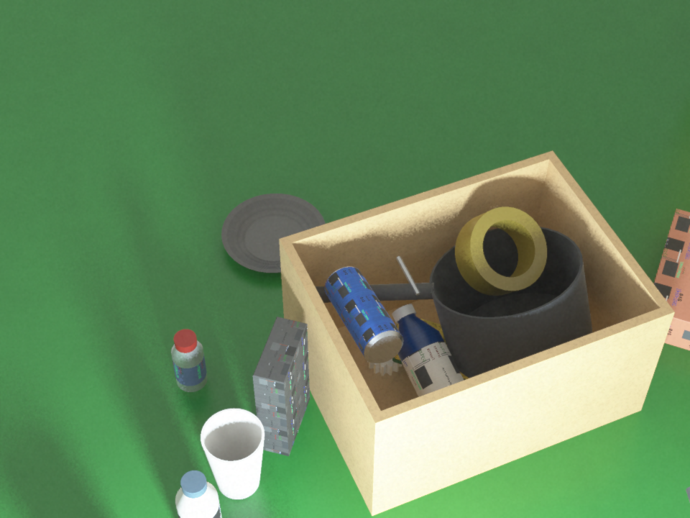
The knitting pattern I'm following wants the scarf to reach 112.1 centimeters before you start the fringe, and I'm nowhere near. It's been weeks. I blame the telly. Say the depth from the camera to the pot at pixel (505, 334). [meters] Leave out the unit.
1.52

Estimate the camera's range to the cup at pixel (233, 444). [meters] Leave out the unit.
1.58

